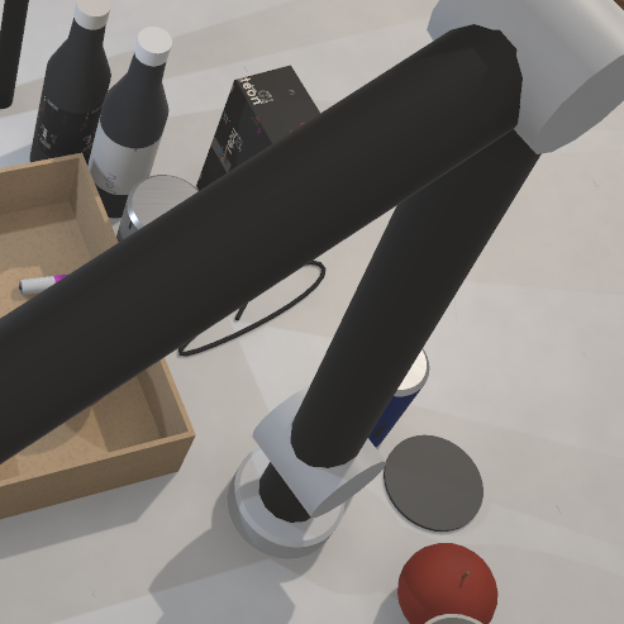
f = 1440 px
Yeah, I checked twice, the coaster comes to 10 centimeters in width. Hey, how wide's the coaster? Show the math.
Real size ≈ 10.0 cm (as stated)
There's nothing to calculate: the width is 10.0 cm.
